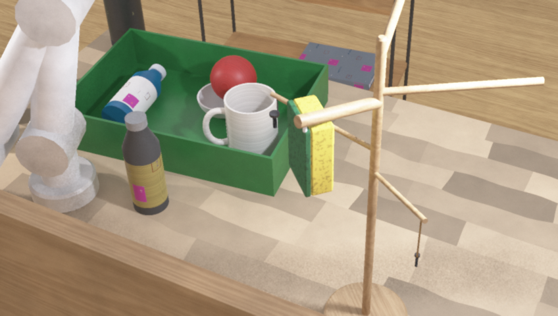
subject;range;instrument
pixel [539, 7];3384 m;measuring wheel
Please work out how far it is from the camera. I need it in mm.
I think there's been a mix-up: it looks like 3384 millimeters, not 3384 m.
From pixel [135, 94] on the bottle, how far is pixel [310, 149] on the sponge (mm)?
approx 624 millimeters
